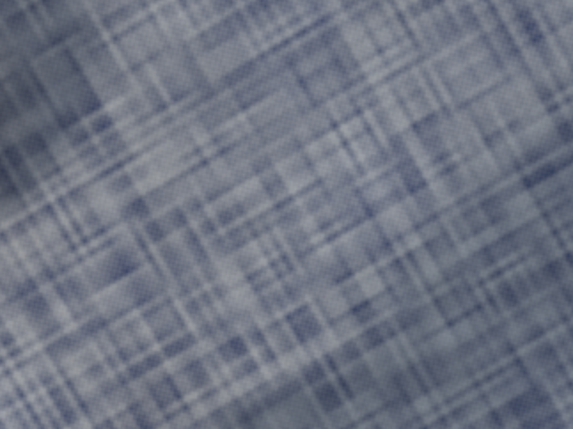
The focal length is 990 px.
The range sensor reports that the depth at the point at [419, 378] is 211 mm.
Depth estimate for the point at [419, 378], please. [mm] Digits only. 211
